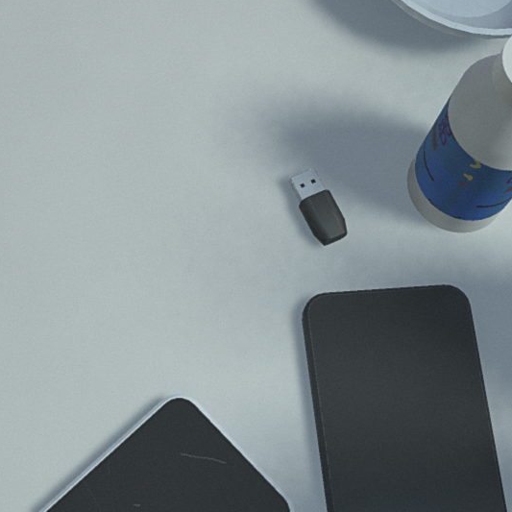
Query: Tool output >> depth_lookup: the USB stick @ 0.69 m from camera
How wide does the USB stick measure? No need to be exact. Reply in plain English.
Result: For the USB stick, the width is 0.02 m.
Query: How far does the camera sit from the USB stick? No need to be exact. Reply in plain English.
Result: The z-distance from the camera to the USB stick is 0.69 m.
